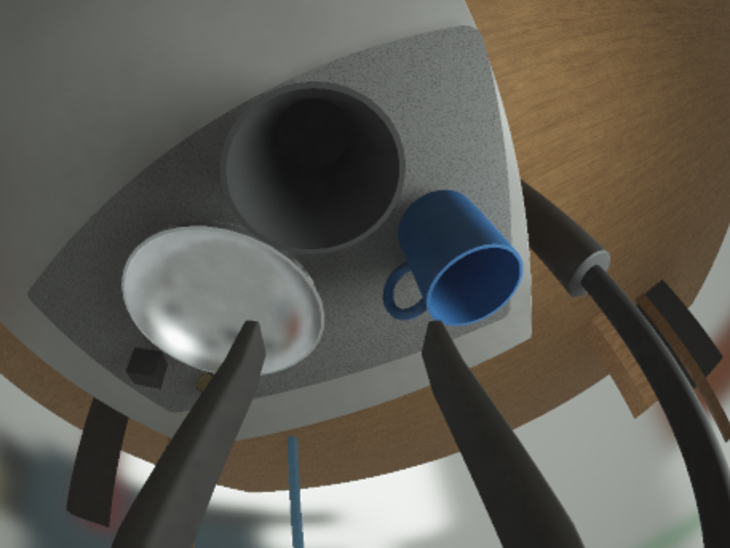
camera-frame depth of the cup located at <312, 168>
216mm
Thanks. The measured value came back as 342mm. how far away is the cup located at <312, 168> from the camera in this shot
342mm
